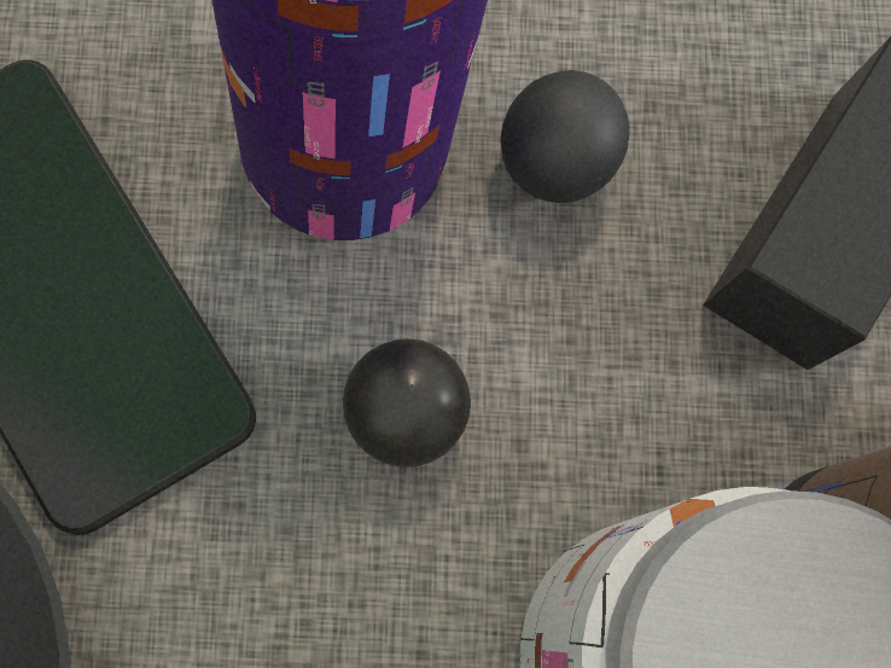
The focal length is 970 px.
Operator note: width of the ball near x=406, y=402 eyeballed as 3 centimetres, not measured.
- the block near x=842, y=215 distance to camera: 29 centimetres
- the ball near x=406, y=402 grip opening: 4 centimetres
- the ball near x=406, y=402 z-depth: 27 centimetres
